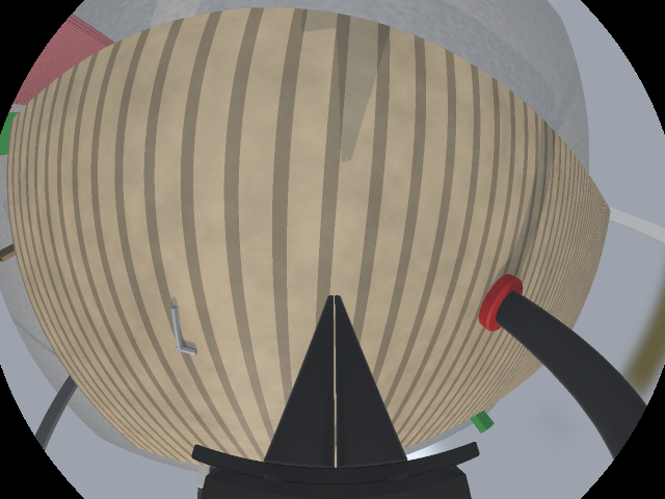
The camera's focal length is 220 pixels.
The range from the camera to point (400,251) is 191 millimetres.
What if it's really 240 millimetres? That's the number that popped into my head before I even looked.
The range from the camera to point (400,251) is 191 millimetres.
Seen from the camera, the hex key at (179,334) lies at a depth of 167 millimetres.
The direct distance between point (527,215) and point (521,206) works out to 28 millimetres.
